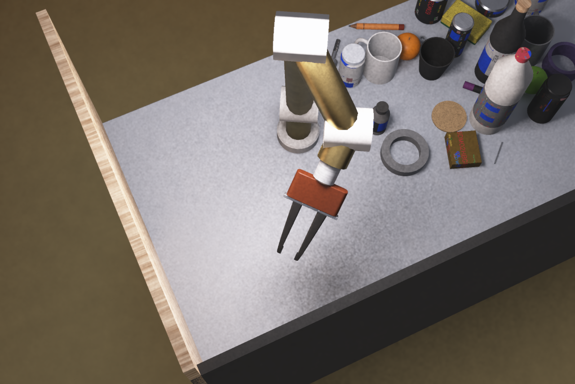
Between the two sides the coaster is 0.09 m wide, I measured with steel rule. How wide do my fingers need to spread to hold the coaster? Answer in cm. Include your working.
True span ≈ 9.0 cm (given)
No estimate is needed, so the answer is 9.0 cm.
